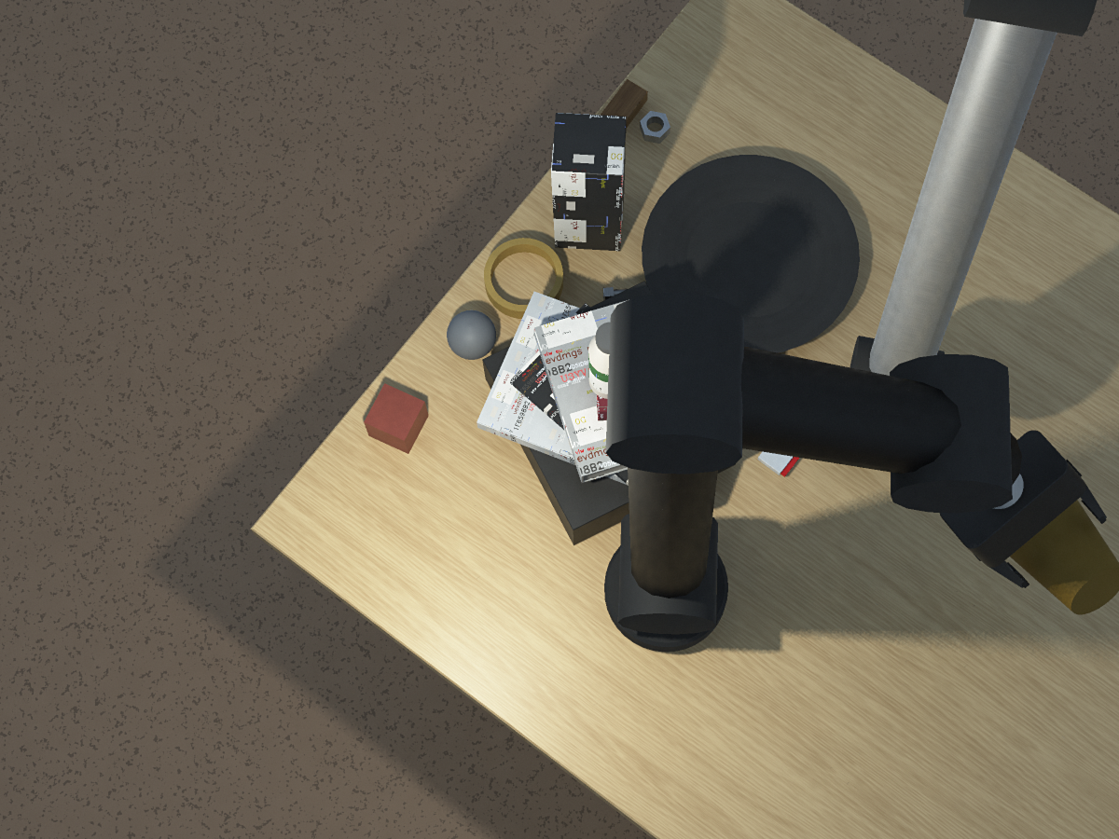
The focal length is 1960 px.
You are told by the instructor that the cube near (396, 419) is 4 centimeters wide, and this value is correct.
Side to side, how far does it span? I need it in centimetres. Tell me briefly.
4 centimeters
